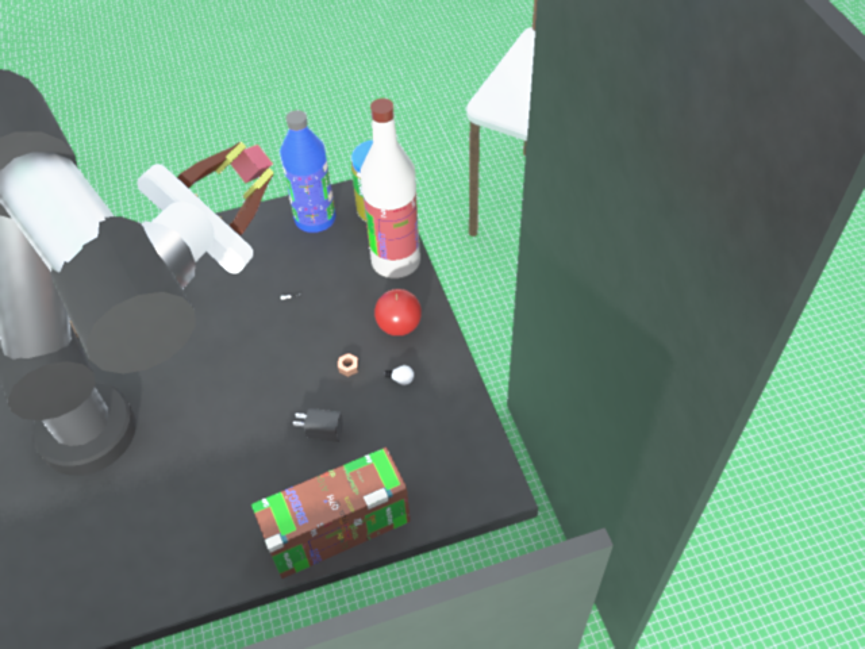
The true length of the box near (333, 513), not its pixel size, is 17cm.
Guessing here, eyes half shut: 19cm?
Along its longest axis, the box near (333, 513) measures 17cm.
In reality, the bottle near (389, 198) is 7.3cm wide.
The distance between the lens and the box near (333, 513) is 104.5cm.
